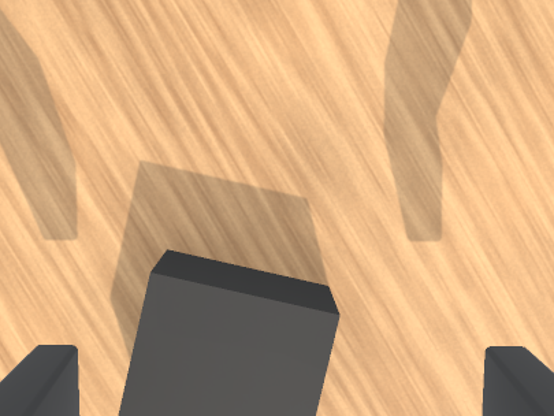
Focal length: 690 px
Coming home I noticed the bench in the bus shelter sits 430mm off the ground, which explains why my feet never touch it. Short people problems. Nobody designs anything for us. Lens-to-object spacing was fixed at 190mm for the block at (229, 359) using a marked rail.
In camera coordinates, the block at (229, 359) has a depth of 190mm.
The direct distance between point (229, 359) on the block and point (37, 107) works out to 97mm.
